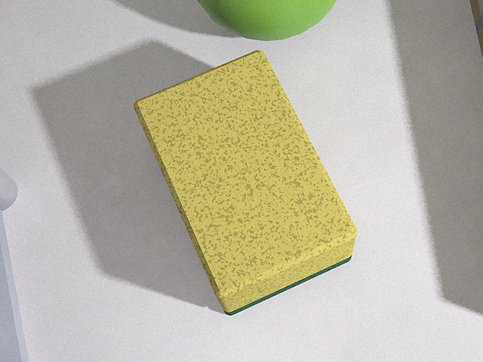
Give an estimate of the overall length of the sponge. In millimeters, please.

I'd say 90 millimeters.

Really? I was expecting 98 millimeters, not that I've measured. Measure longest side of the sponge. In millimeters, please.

I make the sponge about 90 millimeters.

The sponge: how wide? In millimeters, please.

55 millimeters wide.

